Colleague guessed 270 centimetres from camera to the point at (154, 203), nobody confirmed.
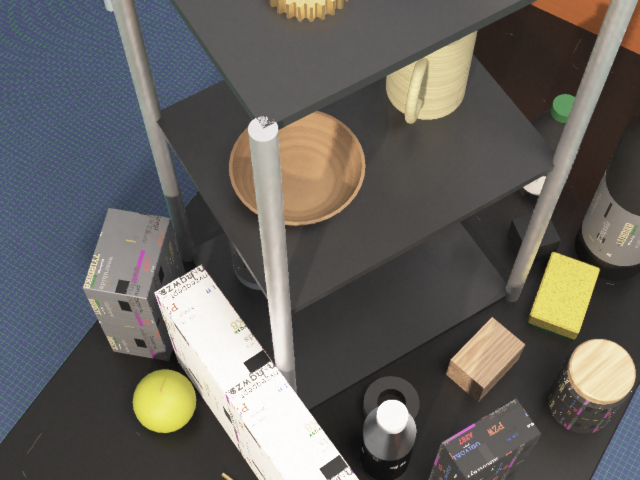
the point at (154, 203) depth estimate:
205.9 centimetres
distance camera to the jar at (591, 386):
105.9 centimetres
